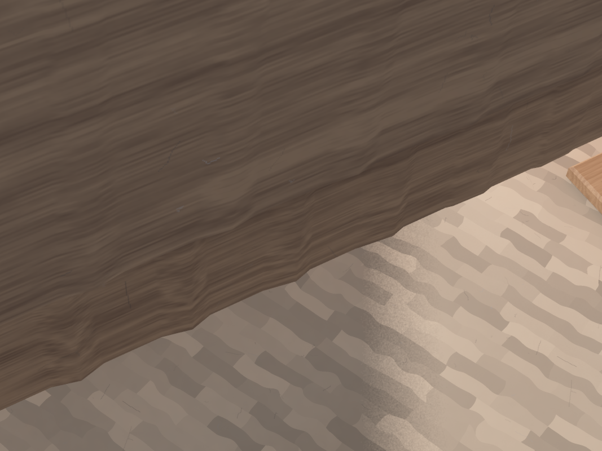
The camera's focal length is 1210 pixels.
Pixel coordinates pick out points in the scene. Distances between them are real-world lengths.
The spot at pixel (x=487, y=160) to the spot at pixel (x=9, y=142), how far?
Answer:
Around 28.9 cm
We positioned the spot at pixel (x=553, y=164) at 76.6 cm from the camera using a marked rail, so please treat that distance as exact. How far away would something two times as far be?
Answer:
153.2 cm
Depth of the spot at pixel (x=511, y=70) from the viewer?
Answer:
Around 45.1 cm
